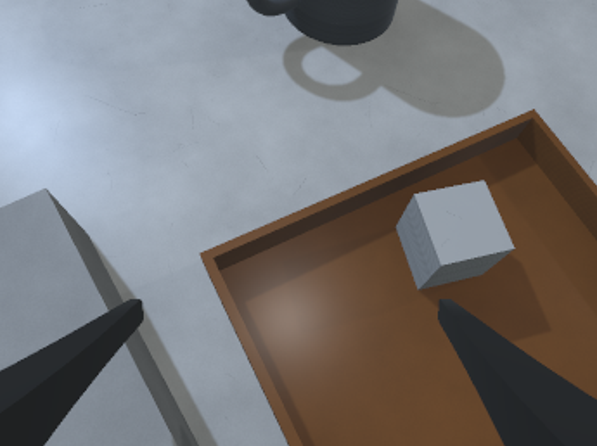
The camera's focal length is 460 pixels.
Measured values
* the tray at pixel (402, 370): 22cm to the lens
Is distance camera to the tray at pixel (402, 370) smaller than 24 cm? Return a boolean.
true
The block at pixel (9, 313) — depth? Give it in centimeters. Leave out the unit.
18
